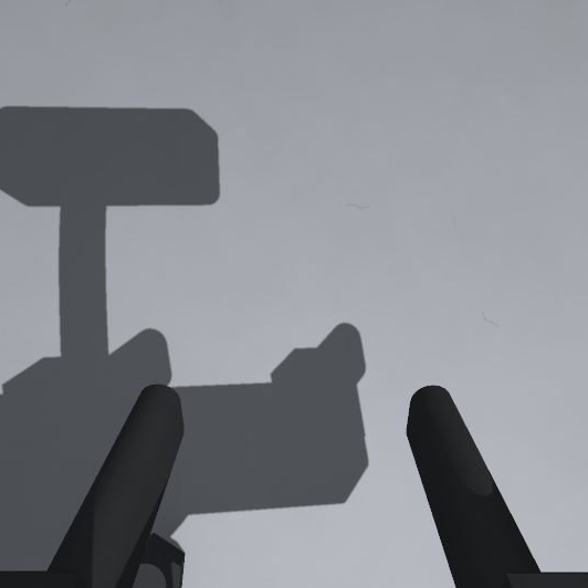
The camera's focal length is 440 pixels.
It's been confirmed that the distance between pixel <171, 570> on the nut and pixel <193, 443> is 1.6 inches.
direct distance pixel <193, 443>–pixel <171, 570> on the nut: 1.6 inches
